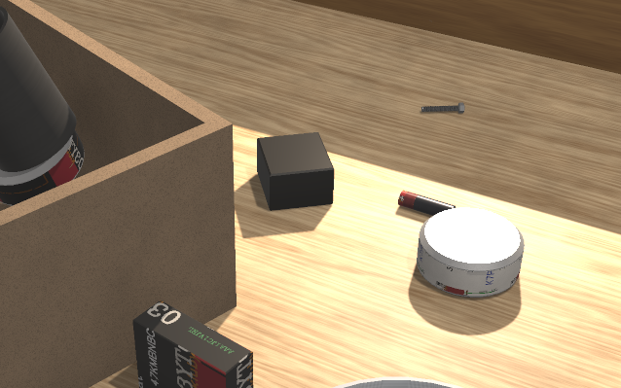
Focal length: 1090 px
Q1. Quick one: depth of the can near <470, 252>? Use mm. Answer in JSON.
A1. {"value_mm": 882}

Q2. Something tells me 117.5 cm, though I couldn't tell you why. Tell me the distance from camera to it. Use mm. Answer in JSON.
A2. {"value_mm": 882}

